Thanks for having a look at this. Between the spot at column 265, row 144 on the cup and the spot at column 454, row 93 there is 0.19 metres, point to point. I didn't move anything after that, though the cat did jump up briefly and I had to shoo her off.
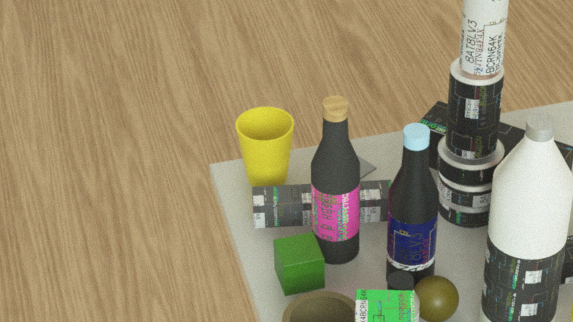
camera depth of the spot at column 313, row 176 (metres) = 1.13
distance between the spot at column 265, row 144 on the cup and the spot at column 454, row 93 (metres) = 0.19
